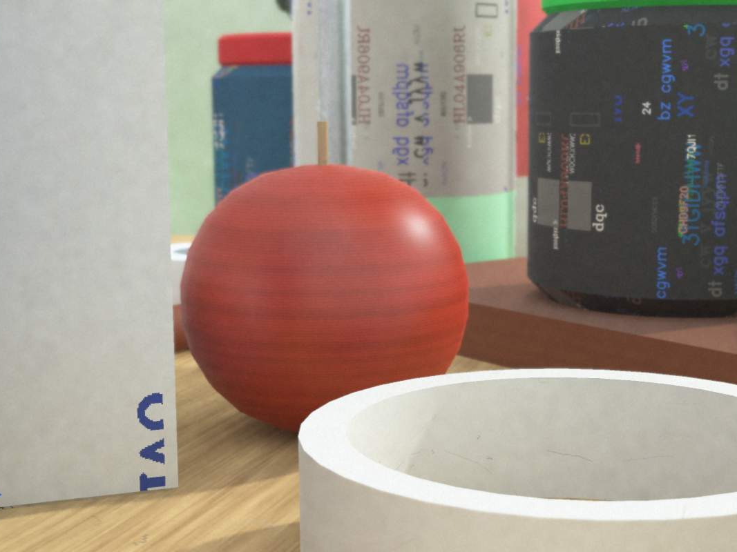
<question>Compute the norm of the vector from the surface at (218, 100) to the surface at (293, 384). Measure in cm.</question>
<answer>35.3</answer>
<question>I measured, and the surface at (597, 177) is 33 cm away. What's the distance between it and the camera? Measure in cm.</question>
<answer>33</answer>
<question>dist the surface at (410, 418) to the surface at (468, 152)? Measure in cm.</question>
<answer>23.7</answer>
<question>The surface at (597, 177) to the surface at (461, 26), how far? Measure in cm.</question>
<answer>13</answer>
